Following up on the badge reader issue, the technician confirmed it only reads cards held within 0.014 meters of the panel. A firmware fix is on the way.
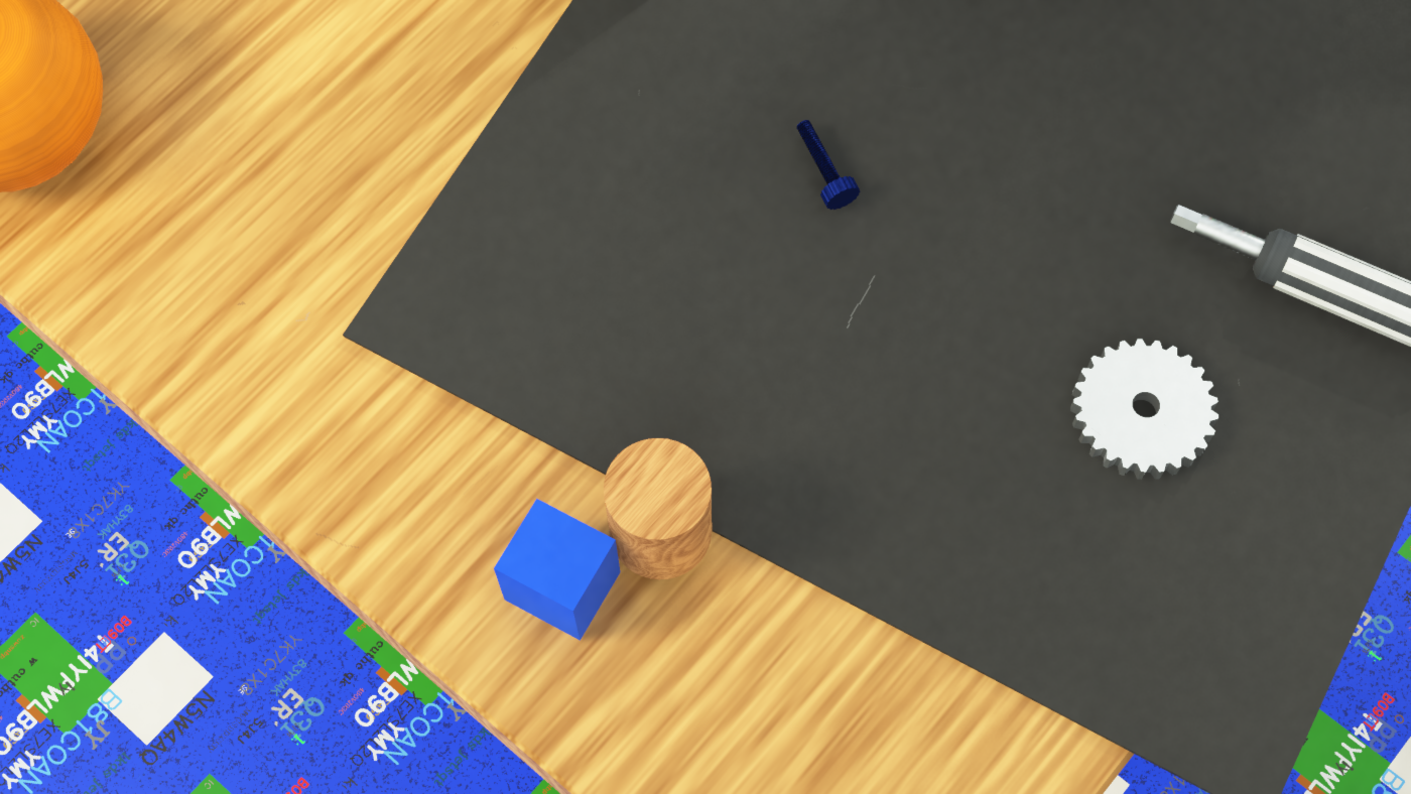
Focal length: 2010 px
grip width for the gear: 0.05 meters
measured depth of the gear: 0.74 meters
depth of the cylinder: 0.69 meters
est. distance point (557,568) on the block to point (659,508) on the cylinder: 0.04 meters
